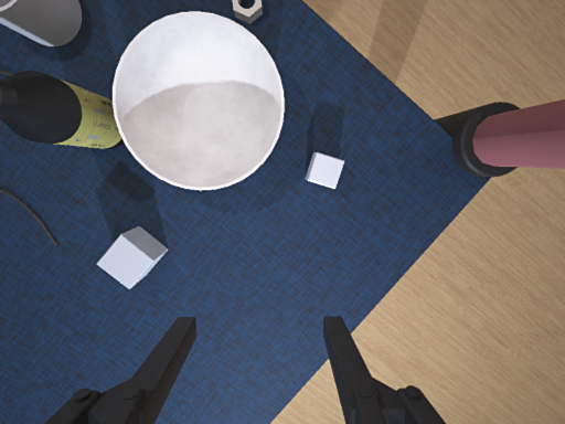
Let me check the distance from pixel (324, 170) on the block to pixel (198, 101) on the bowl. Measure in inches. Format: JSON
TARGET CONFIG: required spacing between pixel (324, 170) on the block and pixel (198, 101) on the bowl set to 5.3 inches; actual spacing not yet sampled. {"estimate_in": 6.9}
